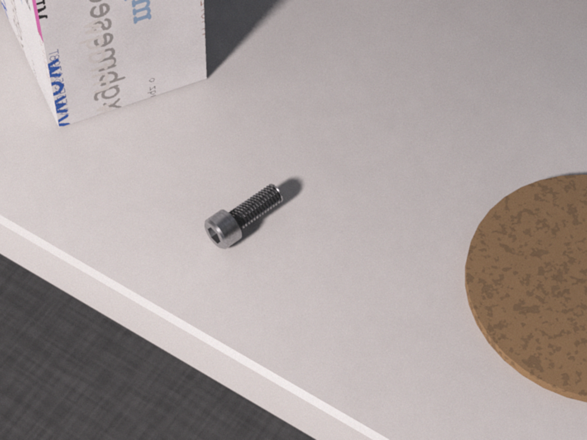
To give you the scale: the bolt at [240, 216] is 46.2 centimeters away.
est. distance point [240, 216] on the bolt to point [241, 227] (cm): 0.4
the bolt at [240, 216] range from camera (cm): 46.2
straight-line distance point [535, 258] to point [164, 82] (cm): 15.3
